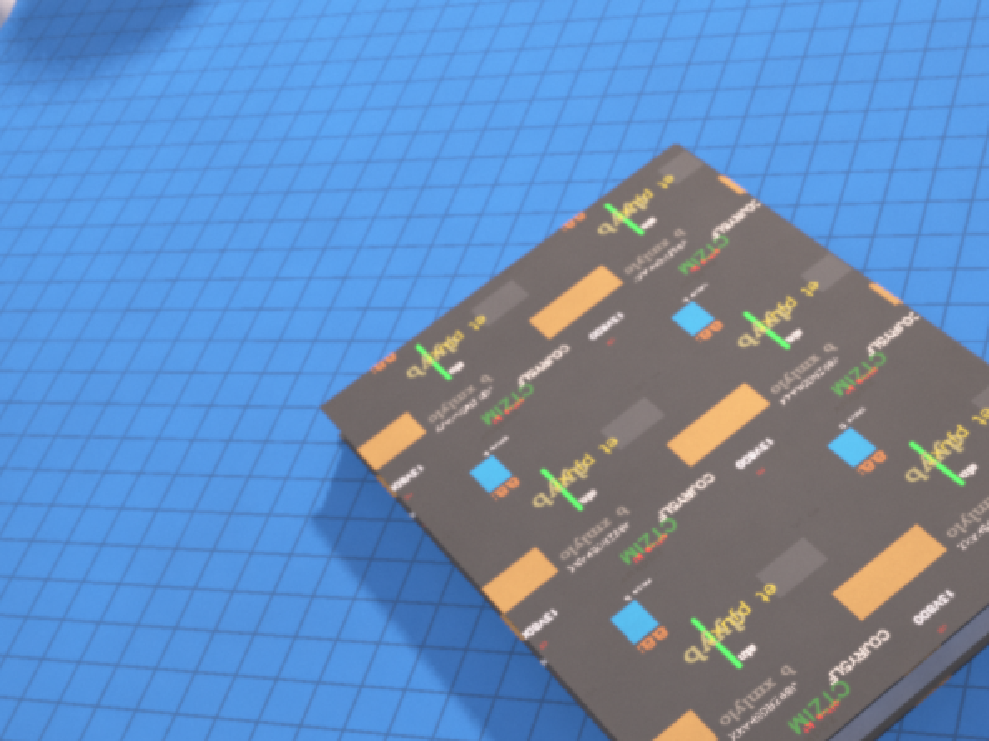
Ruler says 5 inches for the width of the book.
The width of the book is 5 inches.
